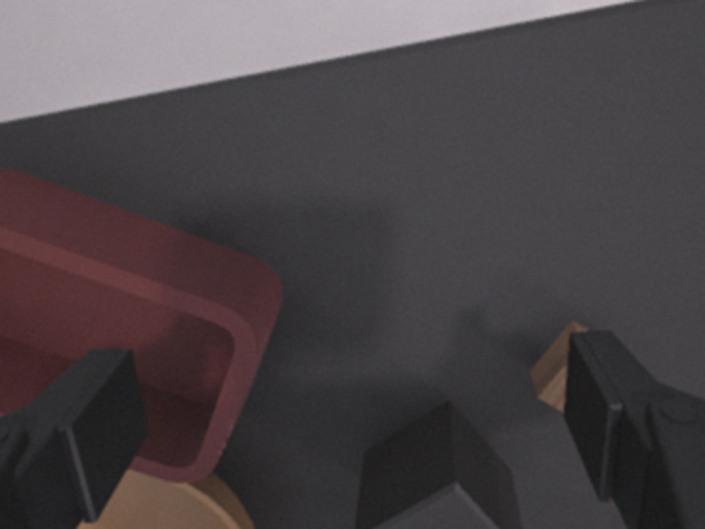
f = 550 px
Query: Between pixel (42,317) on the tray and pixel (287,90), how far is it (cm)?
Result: 12.2 cm
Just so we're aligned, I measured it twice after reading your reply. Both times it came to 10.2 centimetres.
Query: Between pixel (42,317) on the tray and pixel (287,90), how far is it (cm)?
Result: 10.2 cm
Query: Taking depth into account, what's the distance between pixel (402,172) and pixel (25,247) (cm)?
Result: 9.2 cm
